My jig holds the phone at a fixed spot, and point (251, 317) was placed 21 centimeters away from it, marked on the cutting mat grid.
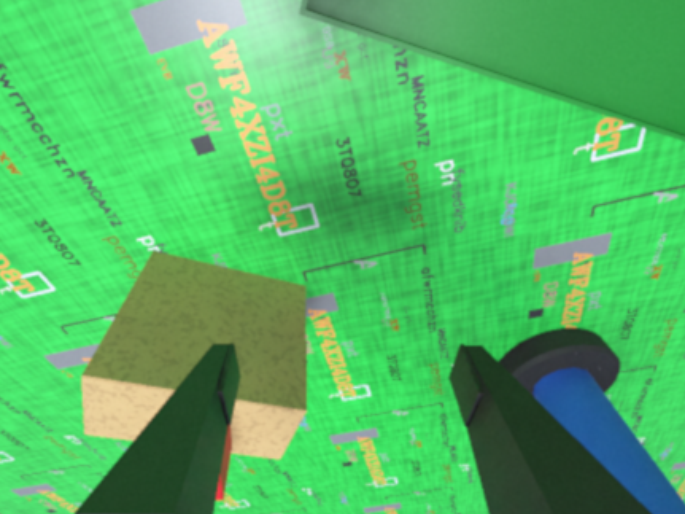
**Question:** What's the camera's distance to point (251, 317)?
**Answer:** 21 centimeters

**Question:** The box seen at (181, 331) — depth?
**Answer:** approx. 18.5 centimeters

